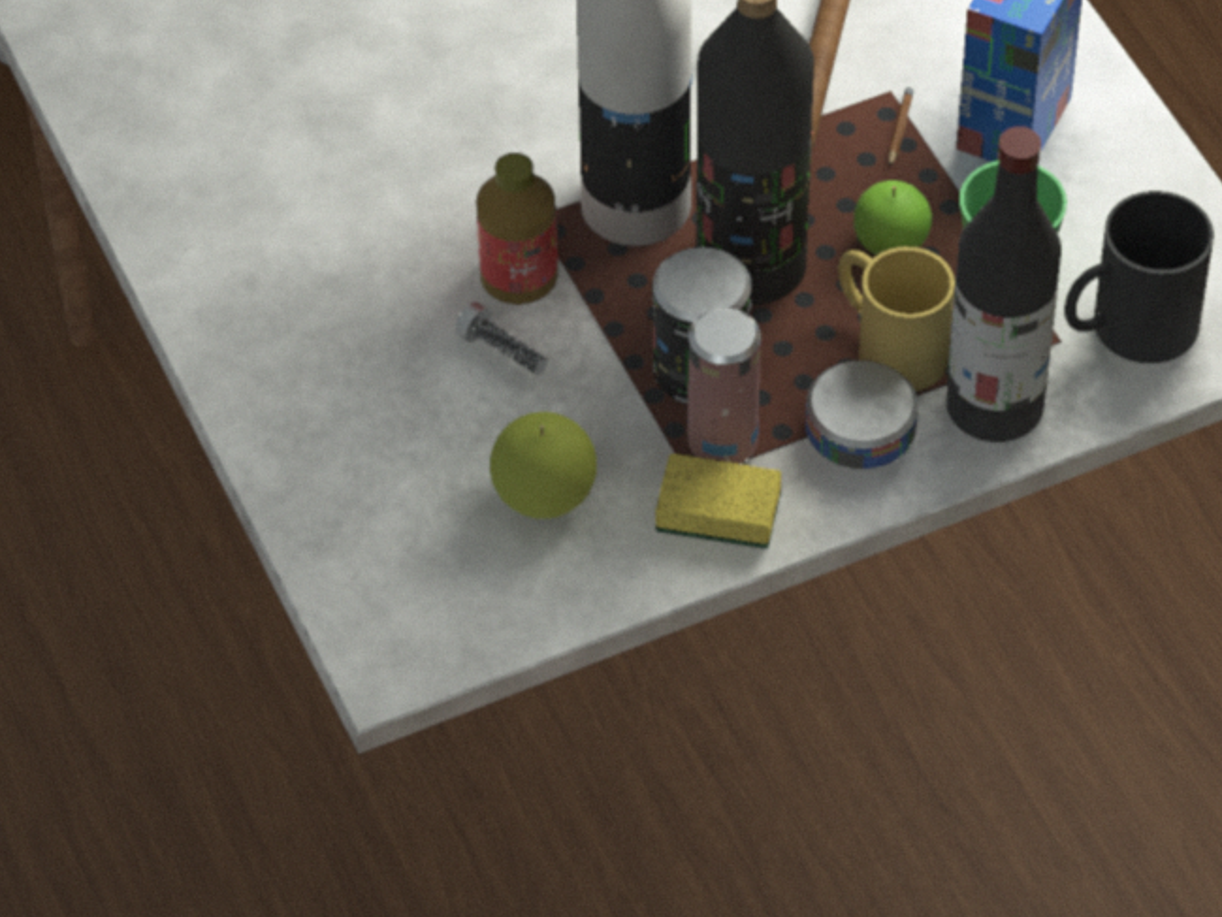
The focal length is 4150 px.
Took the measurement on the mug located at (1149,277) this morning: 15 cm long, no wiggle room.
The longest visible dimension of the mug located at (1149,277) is 15 cm.
